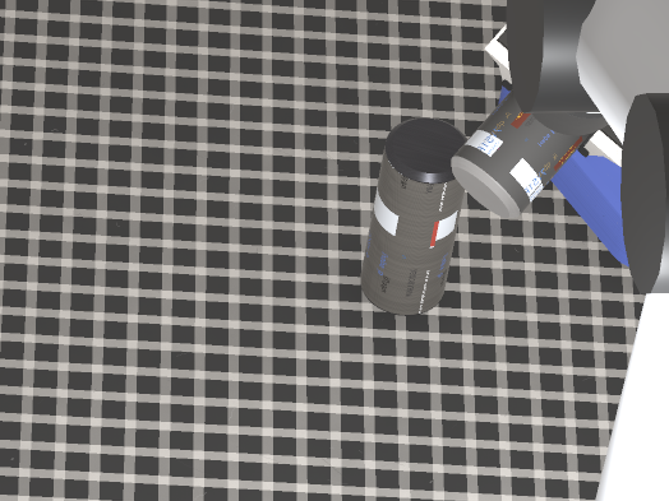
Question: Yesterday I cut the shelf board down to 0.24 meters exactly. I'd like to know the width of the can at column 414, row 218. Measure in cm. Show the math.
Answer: Distance ≈ 315.4 cm
Edges: (372, 208), (458, 224)
Size in pixels = sqrt((458 - 372)^2 + (224 - 208)^2) = 87 px
Focal length ≈ 5160 px
Physical size = distance * size in pixels / focal length = 315.4 * 87 / 5160 = 5.3 cm
